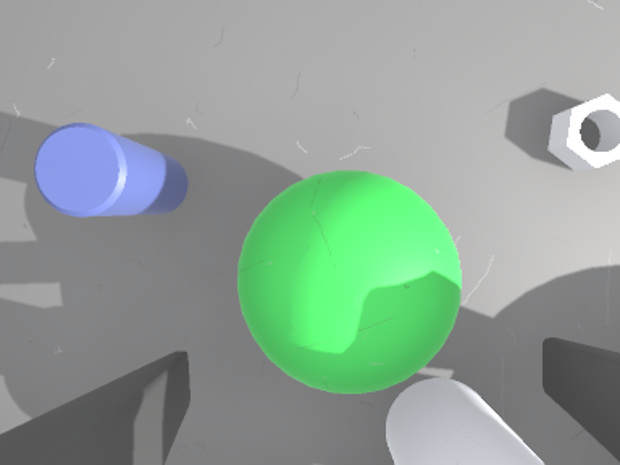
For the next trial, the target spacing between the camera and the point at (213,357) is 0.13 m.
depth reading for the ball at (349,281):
0.087 m
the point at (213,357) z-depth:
0.145 m
